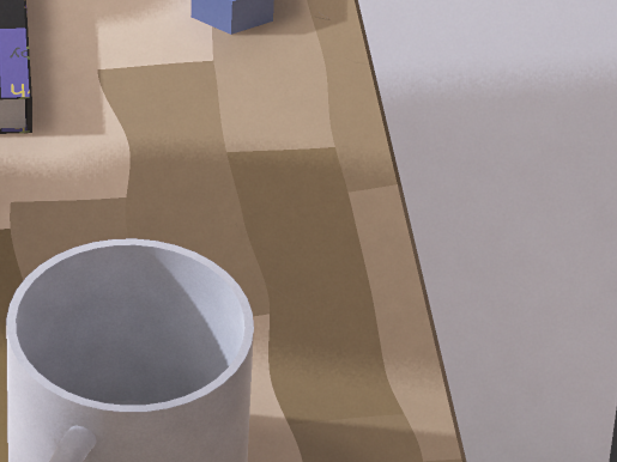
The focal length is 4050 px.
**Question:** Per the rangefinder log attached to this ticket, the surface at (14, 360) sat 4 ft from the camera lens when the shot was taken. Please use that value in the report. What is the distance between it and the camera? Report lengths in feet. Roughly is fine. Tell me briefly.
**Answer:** That's 4 ft.

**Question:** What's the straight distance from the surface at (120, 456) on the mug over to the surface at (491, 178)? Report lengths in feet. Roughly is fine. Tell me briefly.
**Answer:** I get 4 ft.

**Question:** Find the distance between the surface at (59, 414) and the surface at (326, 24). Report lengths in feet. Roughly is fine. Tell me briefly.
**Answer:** 1 ft

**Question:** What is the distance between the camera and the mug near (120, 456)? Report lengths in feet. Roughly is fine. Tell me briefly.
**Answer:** 4 ft.

